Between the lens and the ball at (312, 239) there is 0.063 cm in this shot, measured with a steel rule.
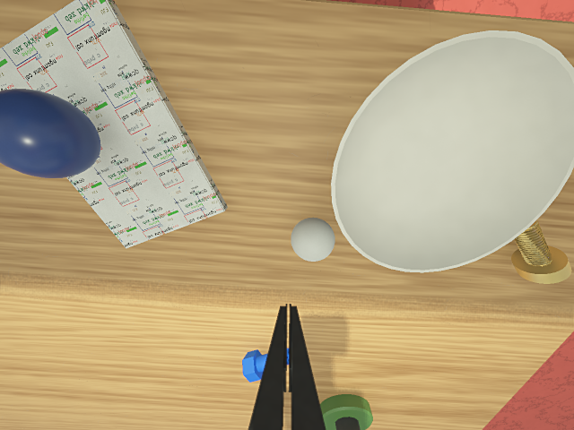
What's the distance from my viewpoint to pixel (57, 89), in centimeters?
approximately 16.6 cm
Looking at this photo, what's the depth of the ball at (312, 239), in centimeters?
Roughly 18.6 cm. The 0.063 cm figure must have the wrong number or unit.
